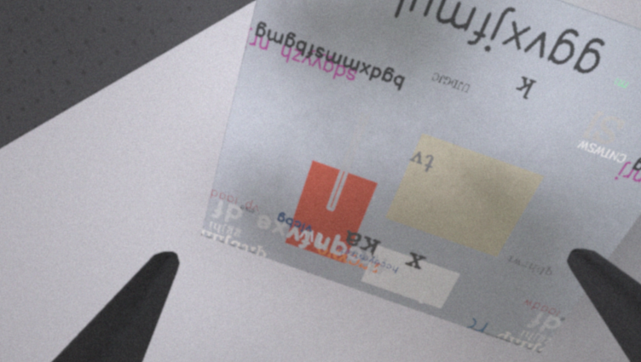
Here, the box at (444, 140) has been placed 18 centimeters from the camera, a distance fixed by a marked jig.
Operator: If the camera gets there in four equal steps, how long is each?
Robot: 4.5 centimeters
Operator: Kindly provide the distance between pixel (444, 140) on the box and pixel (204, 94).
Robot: 13.4 centimeters
